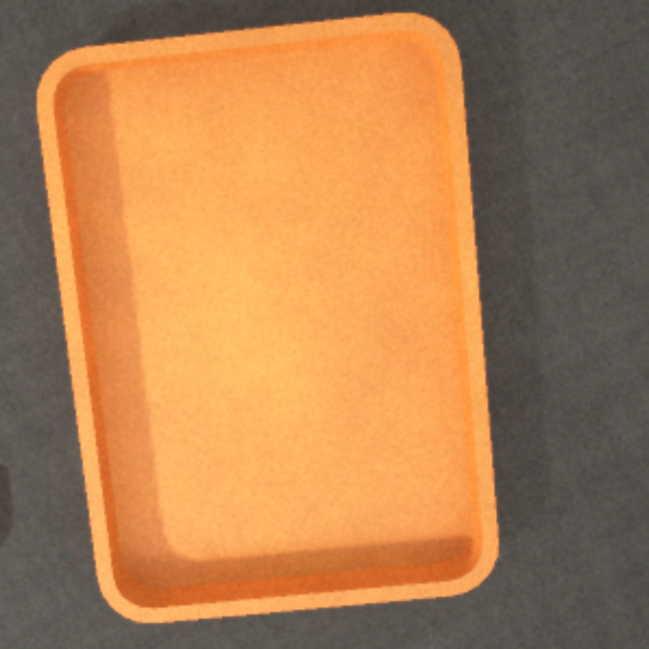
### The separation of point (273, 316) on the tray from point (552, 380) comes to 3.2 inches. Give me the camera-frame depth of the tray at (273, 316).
8.2 inches.

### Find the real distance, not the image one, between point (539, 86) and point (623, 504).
4.8 inches.

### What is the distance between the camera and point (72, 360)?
7.7 inches.

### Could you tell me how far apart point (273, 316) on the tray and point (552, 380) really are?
3.2 inches.

